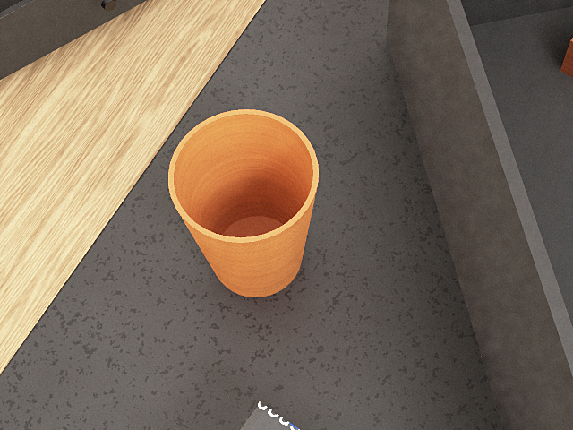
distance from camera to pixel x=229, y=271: 617 mm
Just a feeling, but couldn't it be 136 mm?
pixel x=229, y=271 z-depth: 617 mm
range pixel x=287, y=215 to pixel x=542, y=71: 210 mm
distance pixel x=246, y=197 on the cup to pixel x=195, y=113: 92 mm
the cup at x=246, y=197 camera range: 664 mm
